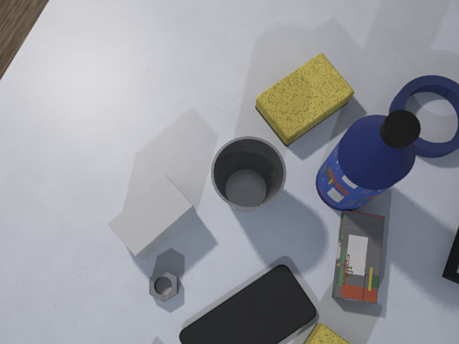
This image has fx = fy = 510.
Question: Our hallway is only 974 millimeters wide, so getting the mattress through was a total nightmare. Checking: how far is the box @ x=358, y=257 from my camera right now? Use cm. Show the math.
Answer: Real span ≈ 5.1 cm
Opposite edges: (336, 254), (380, 259)
Span in pixels = √((380 - 336)² + (259 - 254)²) = 44 px
Distance from the camera = focal length × real span / span in pixels = 510 × 5.1 / 44 = 59.1 cm
